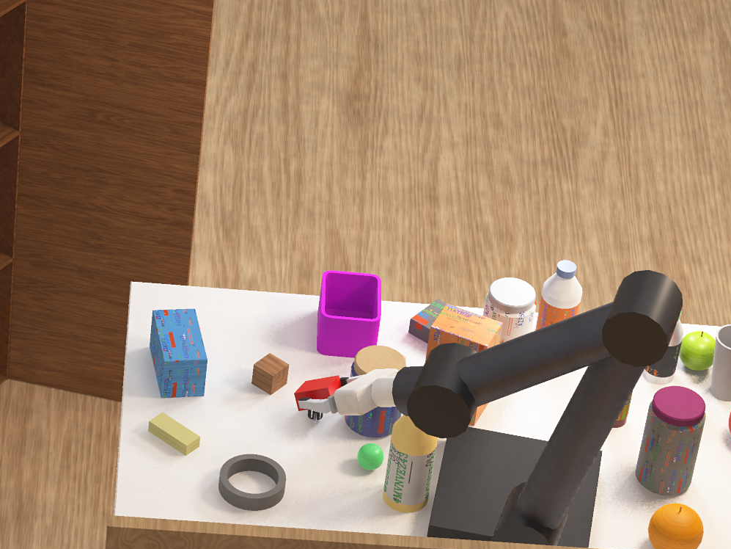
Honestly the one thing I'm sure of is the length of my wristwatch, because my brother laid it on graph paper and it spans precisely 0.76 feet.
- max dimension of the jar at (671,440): 0.5 feet
